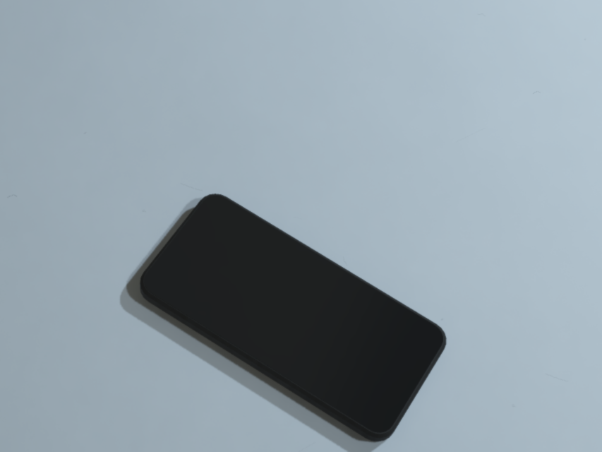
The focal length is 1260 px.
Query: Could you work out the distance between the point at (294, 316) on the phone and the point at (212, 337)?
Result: Between the point at (294, 316) on the phone and the point at (212, 337), the distance is 4.1cm.
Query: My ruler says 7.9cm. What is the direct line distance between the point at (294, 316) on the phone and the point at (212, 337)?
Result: The straight-line distance between the point at (294, 316) on the phone and the point at (212, 337) is 7.9cm.
